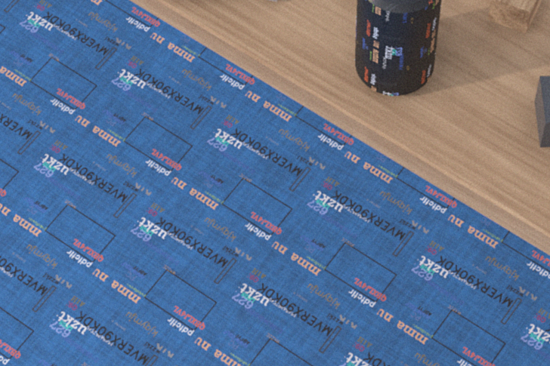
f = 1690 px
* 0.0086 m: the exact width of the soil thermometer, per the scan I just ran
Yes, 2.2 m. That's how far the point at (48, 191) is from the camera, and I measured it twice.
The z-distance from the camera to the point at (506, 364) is 2.1 m.
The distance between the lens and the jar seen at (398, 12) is 1.2 m.
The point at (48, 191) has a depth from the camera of 2.2 m.
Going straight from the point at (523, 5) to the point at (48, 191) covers 1 m.
